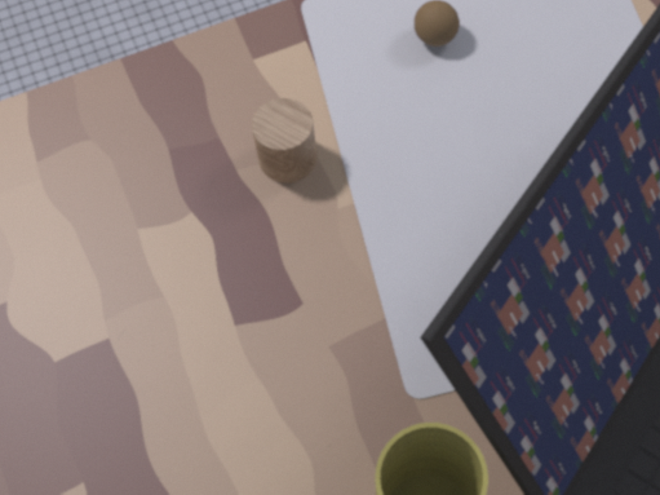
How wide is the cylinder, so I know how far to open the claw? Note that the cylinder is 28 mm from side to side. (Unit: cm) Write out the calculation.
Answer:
True span ≈ 2.8 cm, as given
Answer: 2.8 cm
